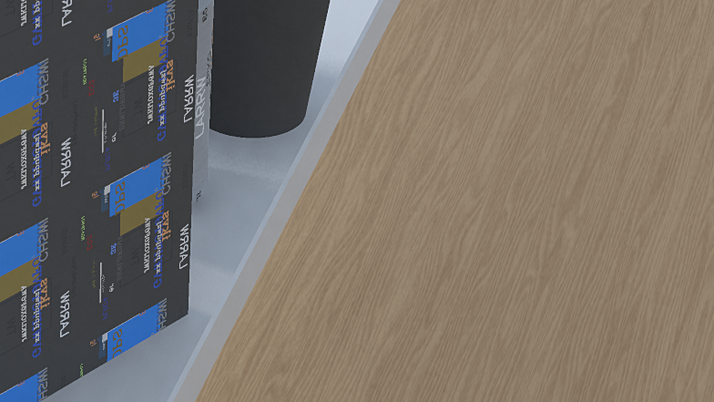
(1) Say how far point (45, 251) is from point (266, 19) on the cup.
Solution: 0.26 meters
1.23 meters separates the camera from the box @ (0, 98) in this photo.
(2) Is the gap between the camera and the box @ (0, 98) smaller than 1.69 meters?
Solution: yes
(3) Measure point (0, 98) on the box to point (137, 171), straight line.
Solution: 0.11 meters
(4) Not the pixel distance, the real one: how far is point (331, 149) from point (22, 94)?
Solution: 1.5 meters
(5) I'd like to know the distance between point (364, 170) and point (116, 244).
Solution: 1.38 meters
